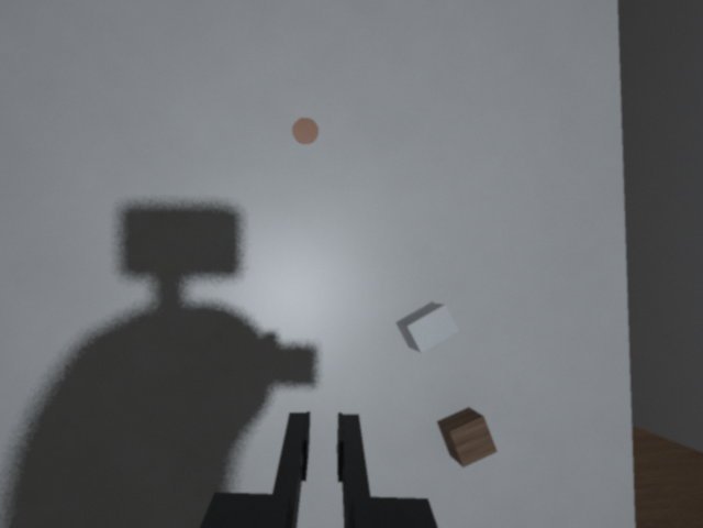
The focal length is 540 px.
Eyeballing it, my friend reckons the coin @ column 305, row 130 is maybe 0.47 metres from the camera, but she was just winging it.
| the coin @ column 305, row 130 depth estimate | 0.396 metres |
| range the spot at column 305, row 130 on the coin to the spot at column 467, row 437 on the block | 0.249 metres |
